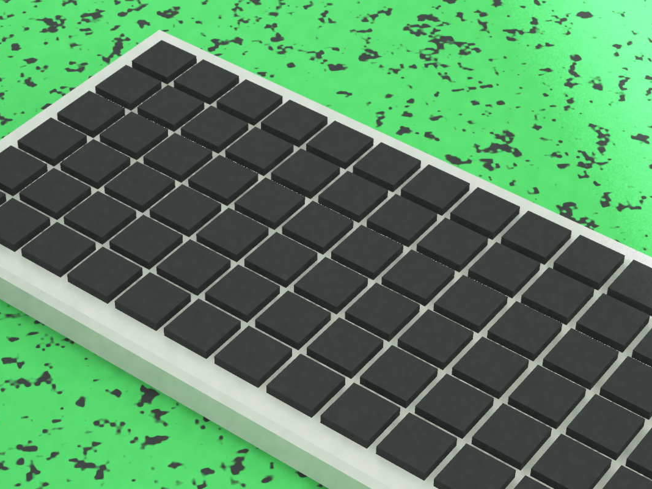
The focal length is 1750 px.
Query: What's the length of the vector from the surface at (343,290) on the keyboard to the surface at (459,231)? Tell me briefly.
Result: 4.6 cm or so.
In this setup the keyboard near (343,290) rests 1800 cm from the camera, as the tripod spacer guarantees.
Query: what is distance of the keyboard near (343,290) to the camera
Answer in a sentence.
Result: That 1800 cm doesn't fit this picture. I'd estimate 52.5 cm.
